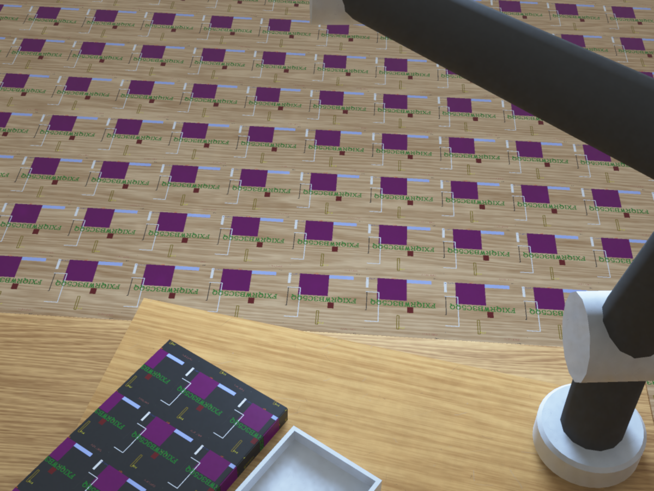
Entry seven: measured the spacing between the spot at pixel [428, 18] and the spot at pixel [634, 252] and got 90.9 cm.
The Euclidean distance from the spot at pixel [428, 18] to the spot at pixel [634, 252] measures 90.9 cm.
